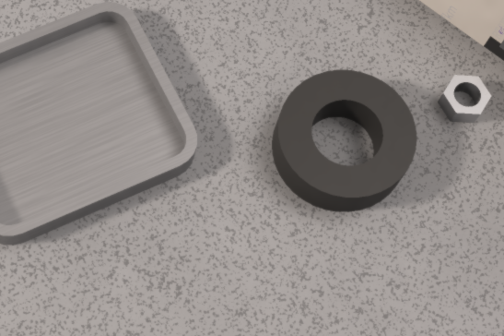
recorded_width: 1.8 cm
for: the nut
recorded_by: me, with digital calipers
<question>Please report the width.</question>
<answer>1.8 cm</answer>
